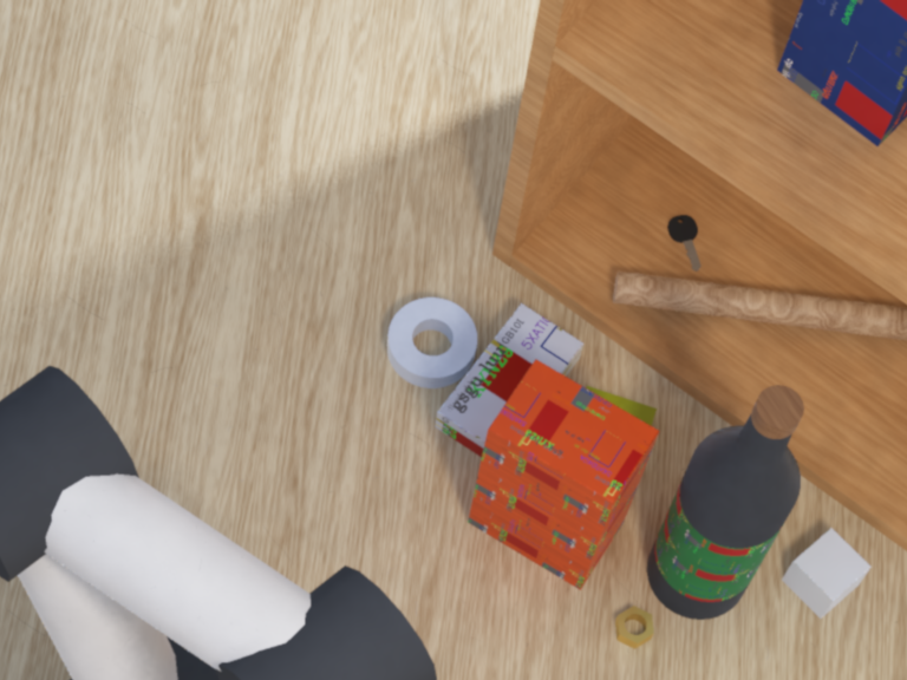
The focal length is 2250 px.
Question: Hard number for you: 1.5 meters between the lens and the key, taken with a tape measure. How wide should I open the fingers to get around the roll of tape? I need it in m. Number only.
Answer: 0.06

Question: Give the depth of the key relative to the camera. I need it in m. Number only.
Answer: 1.5

